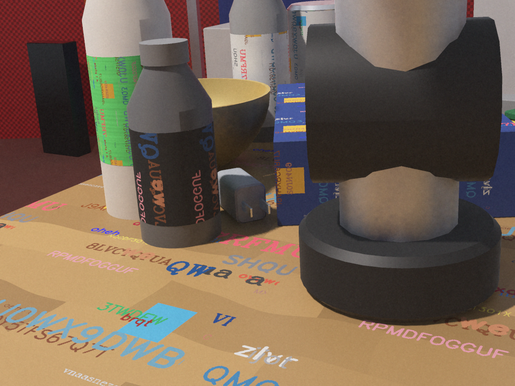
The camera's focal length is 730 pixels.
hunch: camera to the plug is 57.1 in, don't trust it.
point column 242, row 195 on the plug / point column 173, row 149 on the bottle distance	2.7 in.
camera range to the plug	19.3 in.
